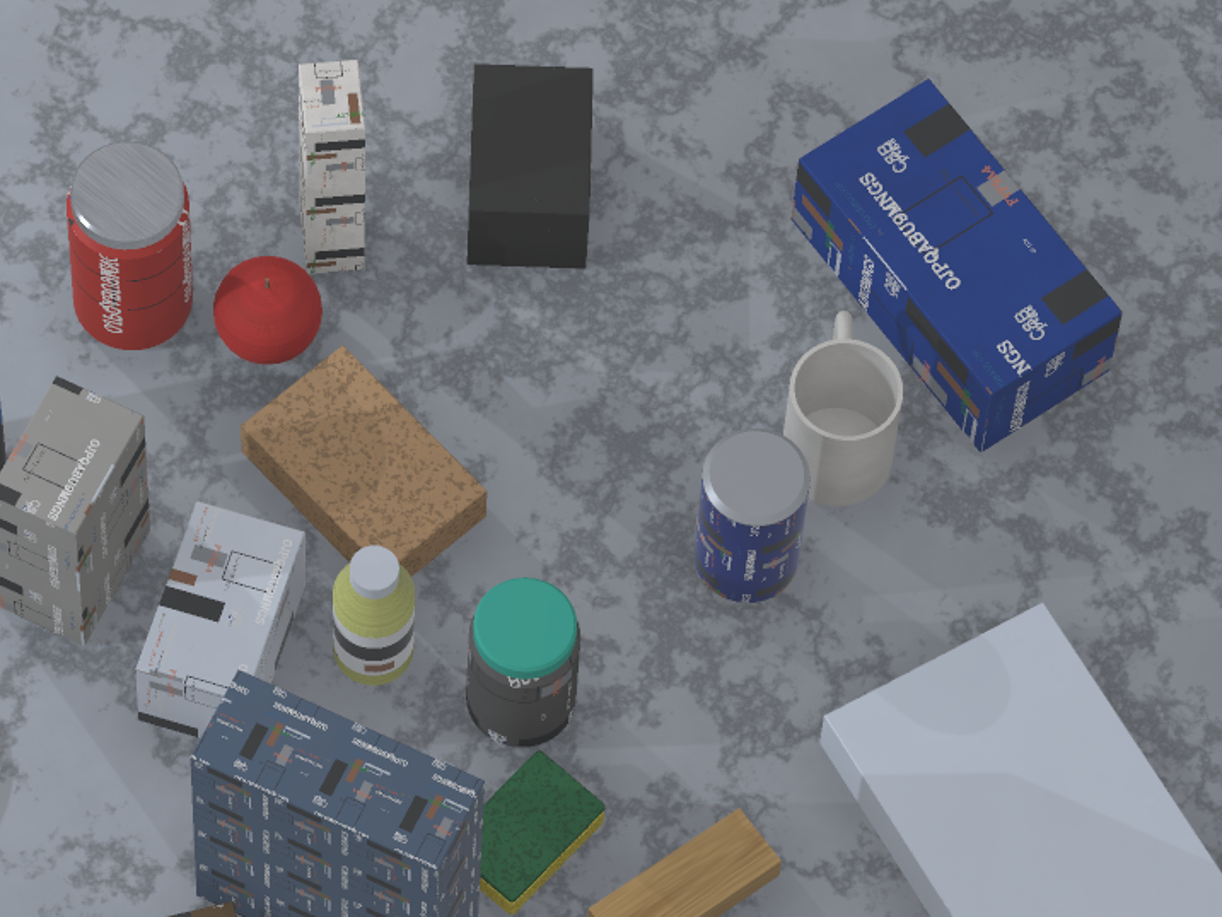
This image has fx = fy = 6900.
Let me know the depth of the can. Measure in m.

4.21 m

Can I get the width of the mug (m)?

0.07 m

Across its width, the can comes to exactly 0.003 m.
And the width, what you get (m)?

I think there's been a mix-up: it looks like 0.06 m, not 0.003 m.

